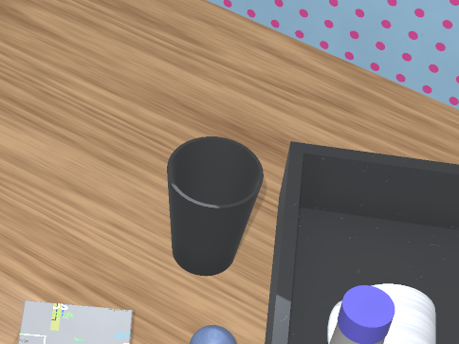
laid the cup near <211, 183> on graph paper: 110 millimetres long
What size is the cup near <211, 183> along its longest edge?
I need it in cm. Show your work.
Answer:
True span ~ 11.0 cm (as stated)
No estimate is needed, so the answer is 11.0 cm.
